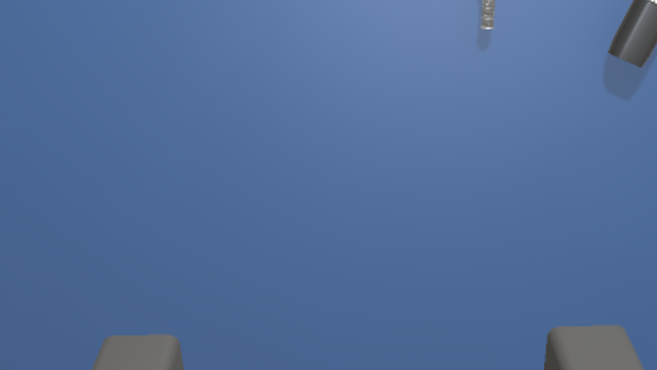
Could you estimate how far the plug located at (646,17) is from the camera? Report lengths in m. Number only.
0.385
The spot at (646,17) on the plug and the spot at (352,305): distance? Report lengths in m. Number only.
0.195
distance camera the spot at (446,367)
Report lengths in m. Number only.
0.458
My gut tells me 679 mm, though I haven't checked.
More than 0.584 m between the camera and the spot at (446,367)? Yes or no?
no
